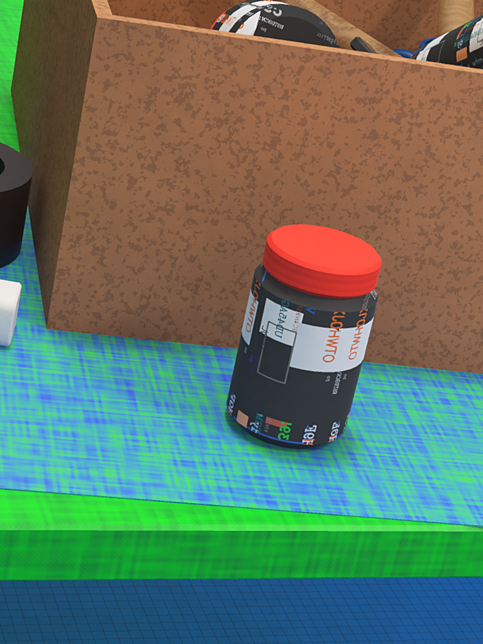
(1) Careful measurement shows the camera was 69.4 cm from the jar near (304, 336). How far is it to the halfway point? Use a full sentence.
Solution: That would be 34.7 cm.
